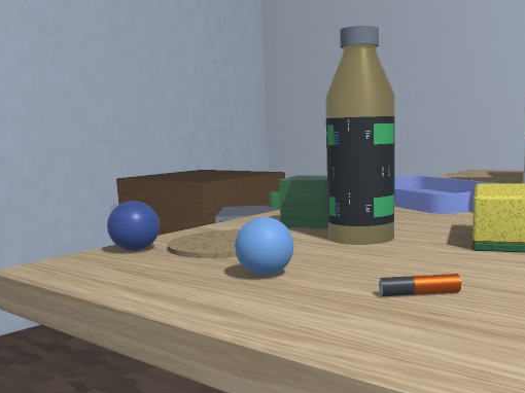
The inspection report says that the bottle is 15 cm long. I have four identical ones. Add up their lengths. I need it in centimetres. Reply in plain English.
It works out to 60 cm.
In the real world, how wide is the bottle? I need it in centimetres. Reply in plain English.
The bottle measures 4.8 cm across.
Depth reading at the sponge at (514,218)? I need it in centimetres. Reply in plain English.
The z-distance from the camera to the sponge at (514,218) is 34.8 cm.
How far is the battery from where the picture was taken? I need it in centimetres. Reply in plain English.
Seen from the camera, the battery lies at a depth of 26.6 cm.
